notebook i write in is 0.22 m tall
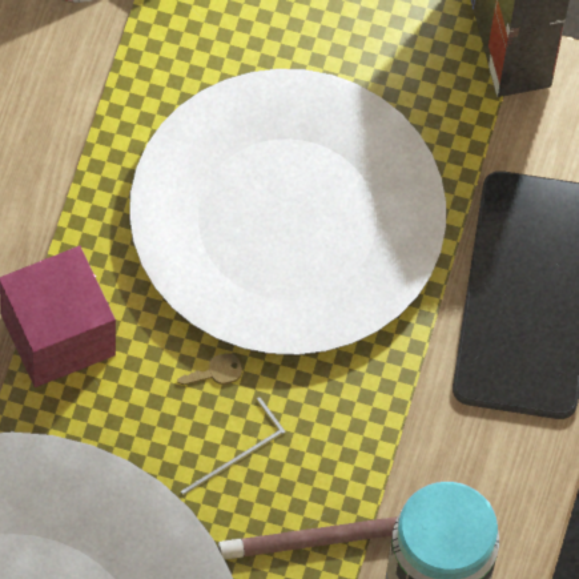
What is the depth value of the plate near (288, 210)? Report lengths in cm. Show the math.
True size ≈ 18.7 cm
Edges: (131, 211), (445, 211)
Size in pixels = 445 - 131 = 314 px
Focal length ≈ 4280 px
Depth = focal length * true size / size in pixels = 4280 * 18.7 / 314 = 254.9 cm
